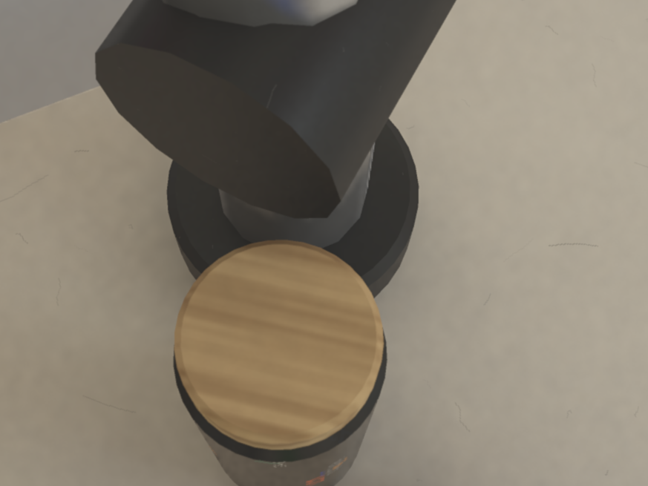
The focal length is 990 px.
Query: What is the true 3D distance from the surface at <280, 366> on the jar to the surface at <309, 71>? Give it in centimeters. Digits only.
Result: 7.7
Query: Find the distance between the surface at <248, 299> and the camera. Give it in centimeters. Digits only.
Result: 26.6
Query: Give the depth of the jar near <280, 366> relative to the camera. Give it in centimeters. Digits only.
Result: 26
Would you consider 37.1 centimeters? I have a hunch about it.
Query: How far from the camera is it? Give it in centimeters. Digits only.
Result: 26
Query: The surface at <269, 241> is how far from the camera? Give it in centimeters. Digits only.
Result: 27.3
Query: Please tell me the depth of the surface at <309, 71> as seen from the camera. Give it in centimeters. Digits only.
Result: 24.6
